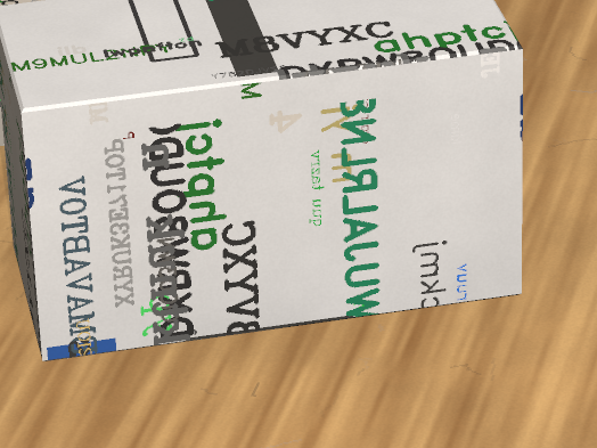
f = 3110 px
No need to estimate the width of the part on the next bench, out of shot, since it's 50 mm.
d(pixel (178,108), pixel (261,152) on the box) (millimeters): 26
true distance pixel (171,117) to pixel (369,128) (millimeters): 52
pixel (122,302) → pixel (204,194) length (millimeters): 37
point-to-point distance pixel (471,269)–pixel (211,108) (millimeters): 90
